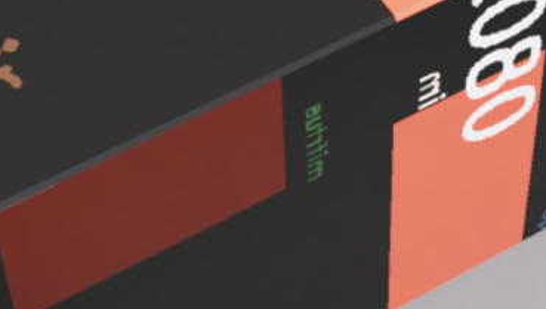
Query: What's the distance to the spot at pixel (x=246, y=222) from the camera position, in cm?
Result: 30.8 cm.
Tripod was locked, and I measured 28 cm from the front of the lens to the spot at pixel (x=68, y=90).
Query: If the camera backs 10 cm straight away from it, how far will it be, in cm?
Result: 38 cm.
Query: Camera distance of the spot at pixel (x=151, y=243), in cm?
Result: 29.4 cm.
